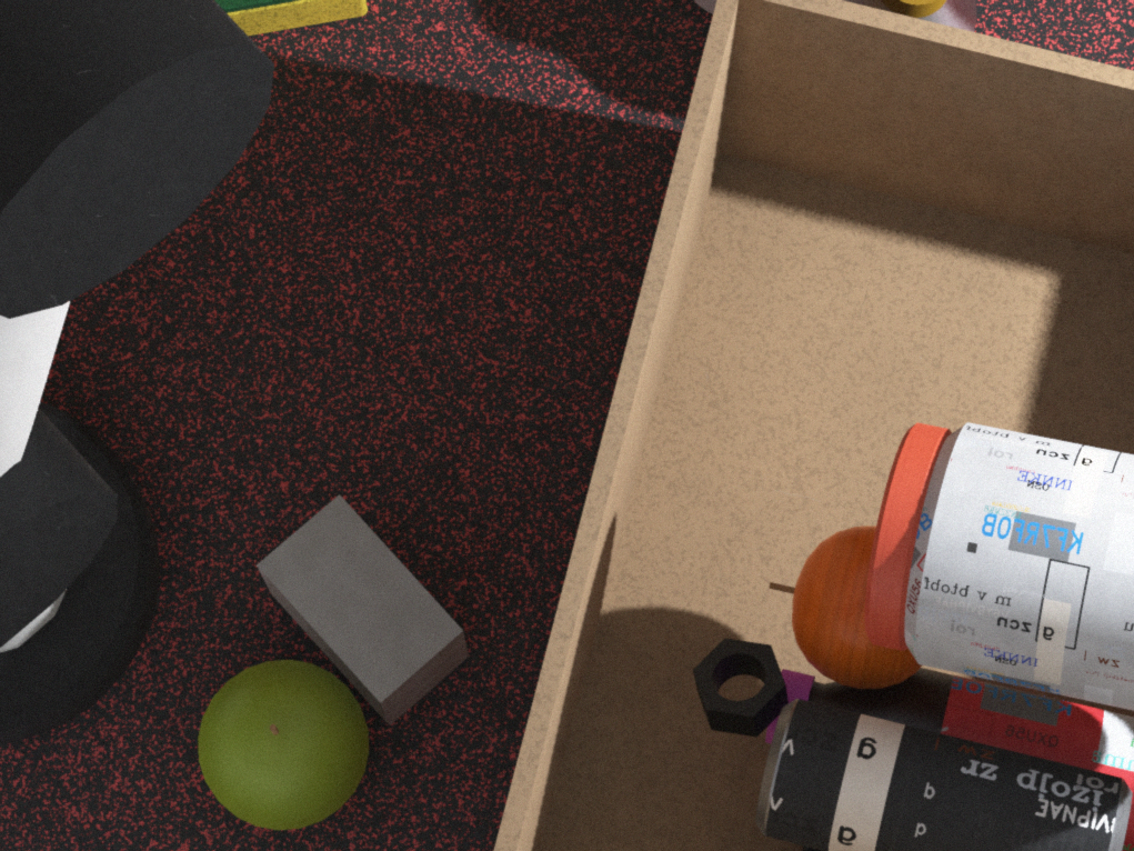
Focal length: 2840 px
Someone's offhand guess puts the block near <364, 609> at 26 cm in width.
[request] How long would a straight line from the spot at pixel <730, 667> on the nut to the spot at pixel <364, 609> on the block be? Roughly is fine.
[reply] Approx. 15 cm
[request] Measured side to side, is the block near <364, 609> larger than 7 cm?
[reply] No
